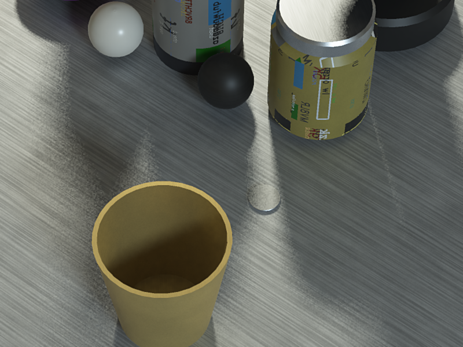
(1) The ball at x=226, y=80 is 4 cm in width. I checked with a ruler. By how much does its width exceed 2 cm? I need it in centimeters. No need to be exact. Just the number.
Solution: 2
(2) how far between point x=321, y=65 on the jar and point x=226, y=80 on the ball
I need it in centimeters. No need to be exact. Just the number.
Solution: 9
